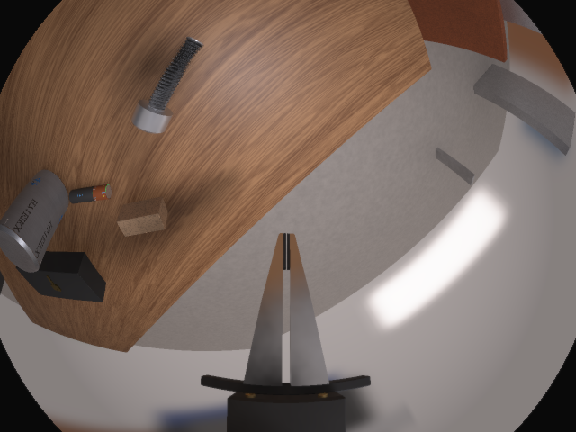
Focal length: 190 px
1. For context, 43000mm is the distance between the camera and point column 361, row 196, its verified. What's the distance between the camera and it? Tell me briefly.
About 1688mm, going by the photo. Is 43000mm a typo?
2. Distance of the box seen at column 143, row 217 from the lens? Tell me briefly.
Approximately 181mm.
